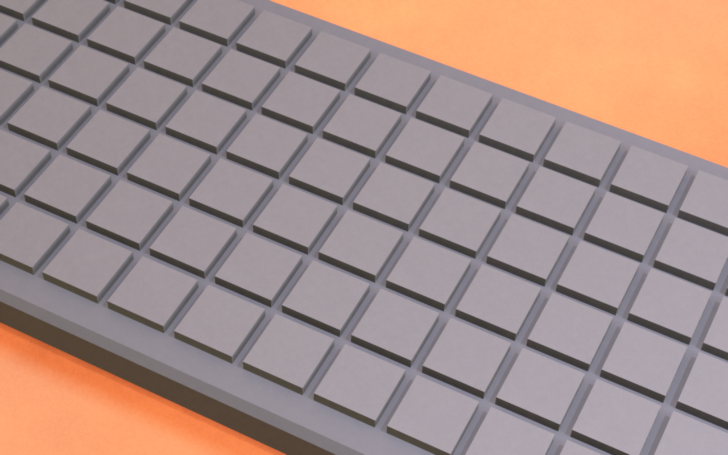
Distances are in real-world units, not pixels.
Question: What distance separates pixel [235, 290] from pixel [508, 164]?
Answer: about 8.2 centimeters

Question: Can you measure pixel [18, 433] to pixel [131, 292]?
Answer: about 4.3 centimeters

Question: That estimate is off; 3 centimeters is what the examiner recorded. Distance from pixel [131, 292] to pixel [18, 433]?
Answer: 3 centimeters

